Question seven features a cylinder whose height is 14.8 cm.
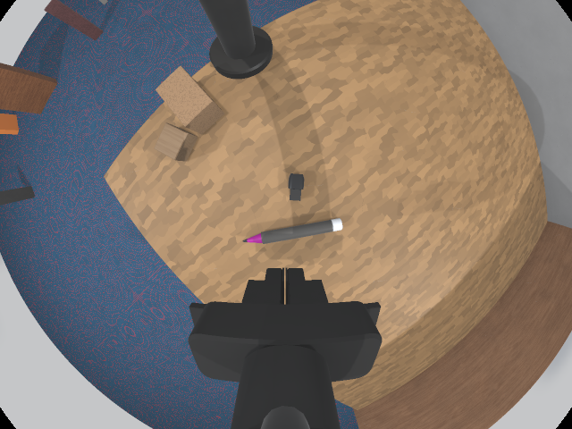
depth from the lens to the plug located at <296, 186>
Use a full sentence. The plug located at <296, 186> sits 27.2 cm from the camera.
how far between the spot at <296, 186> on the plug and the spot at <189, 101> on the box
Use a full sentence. From the spot at <296, 186> on the plug to the spot at <189, 101> on the box it is 17 cm.
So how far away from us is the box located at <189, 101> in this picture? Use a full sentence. Along the camera's viewing axis, the box located at <189, 101> is 20.5 cm out.
